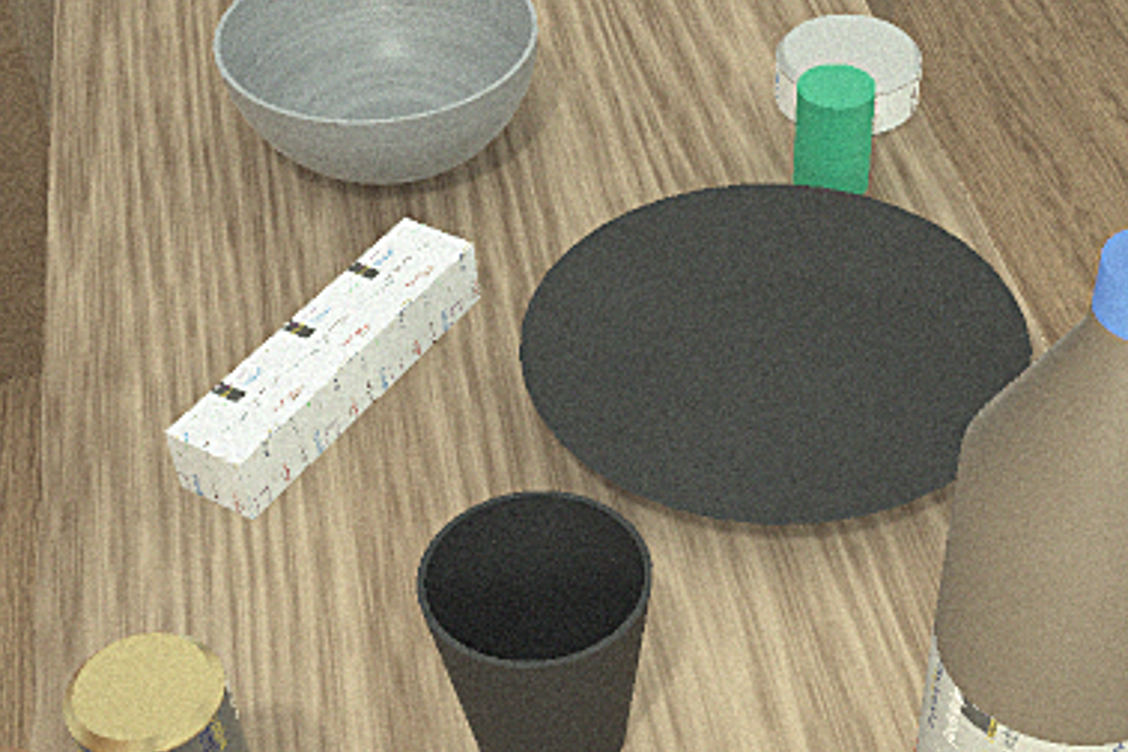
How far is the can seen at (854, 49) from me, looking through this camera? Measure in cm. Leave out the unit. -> 102.8
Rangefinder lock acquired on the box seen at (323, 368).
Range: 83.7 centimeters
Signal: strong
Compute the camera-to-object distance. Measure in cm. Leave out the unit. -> 83.7
